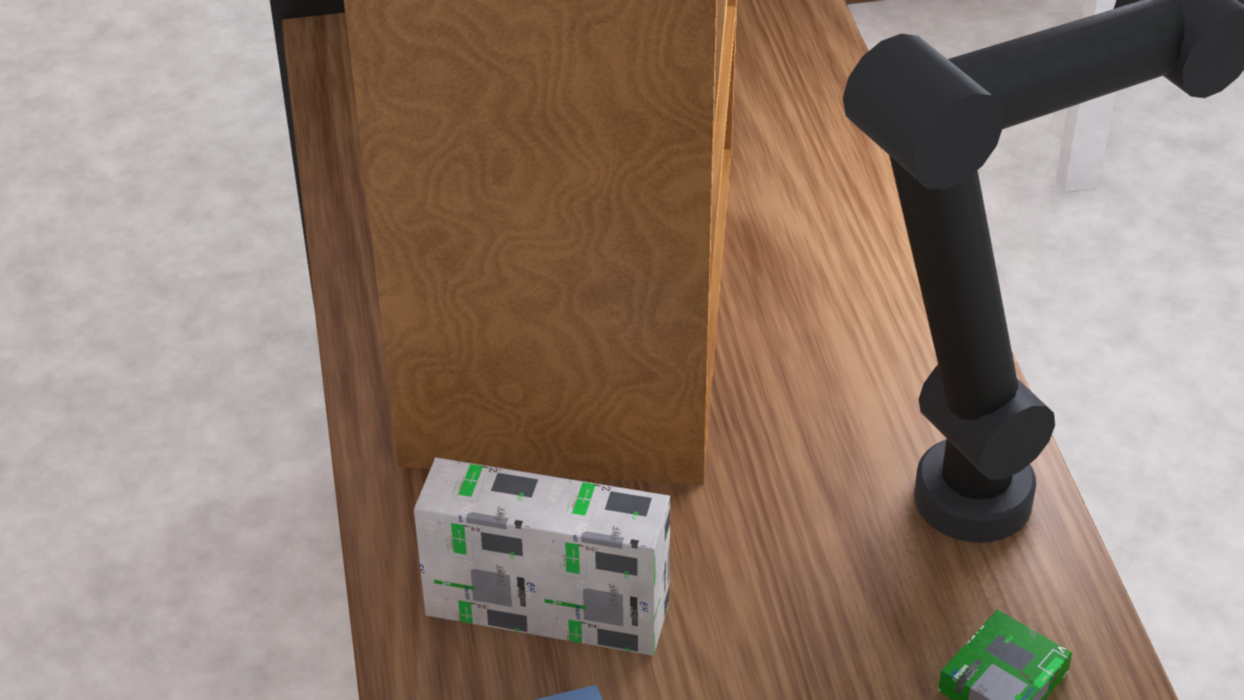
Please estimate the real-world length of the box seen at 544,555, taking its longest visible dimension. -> Approx. 0.7 feet
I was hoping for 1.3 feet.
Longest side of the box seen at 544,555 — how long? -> Approx. 0.7 feet
